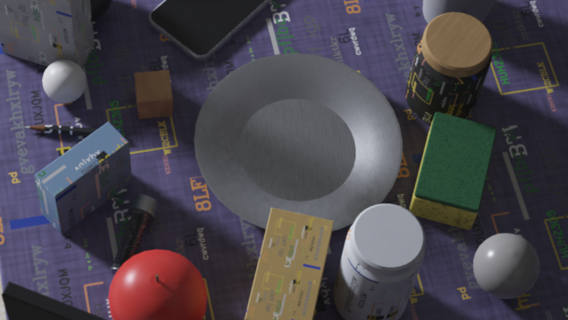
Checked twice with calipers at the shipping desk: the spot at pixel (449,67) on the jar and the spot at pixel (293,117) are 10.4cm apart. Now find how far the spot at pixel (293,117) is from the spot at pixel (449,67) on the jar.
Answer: 10.4cm.
